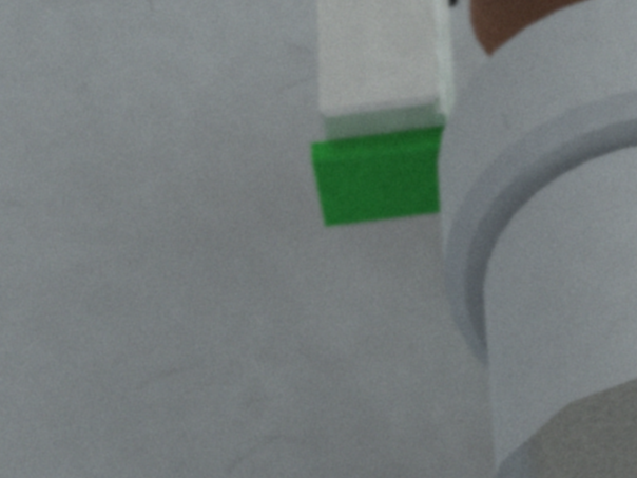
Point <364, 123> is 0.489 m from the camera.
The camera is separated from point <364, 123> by 0.489 m.
